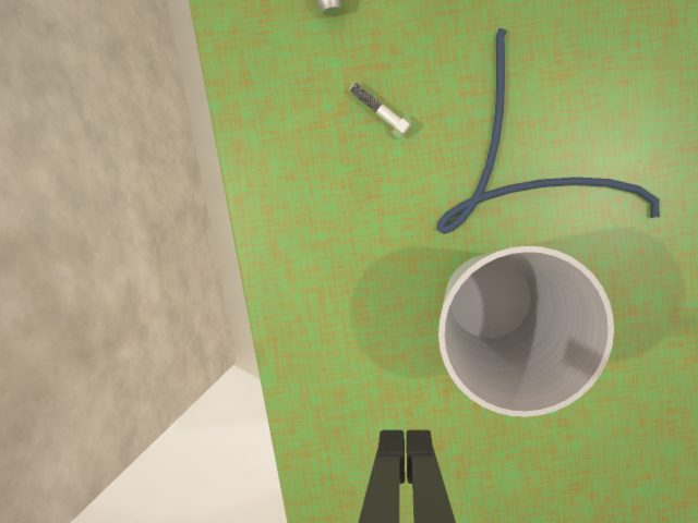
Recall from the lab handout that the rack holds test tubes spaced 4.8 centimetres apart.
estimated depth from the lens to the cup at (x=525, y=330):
31.4 centimetres
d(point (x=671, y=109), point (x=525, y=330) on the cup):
17.9 centimetres
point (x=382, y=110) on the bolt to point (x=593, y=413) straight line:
26.2 centimetres
